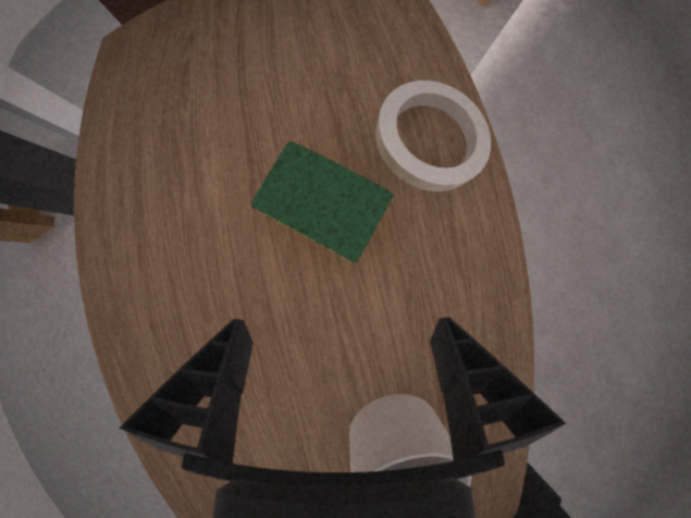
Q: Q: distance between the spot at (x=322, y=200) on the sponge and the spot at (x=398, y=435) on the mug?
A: The distance is about 7.2 inches.
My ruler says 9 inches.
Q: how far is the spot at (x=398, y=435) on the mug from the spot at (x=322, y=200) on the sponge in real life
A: Straight line: 9 inches.
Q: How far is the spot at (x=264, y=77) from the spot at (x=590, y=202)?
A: 29.4 inches
